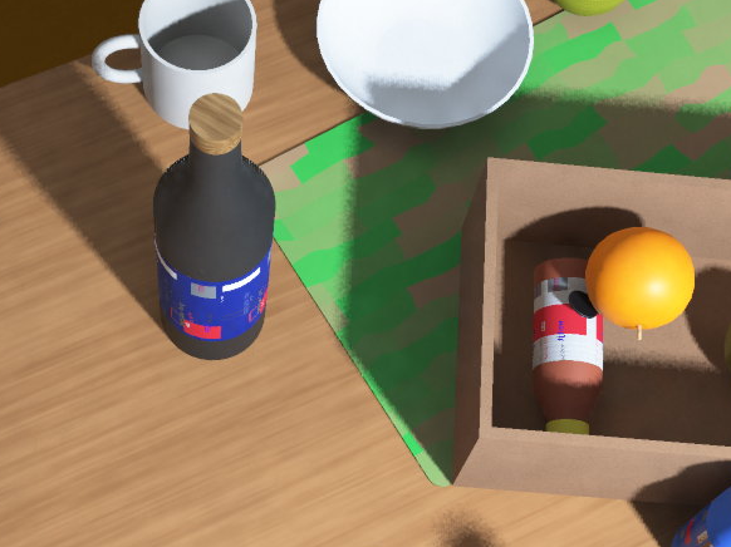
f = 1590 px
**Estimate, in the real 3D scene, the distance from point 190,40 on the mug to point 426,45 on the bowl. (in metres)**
0.185 m

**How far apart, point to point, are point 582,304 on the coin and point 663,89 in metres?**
0.236 m

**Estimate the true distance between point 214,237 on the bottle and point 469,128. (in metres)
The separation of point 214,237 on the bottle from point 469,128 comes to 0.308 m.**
0.308 m

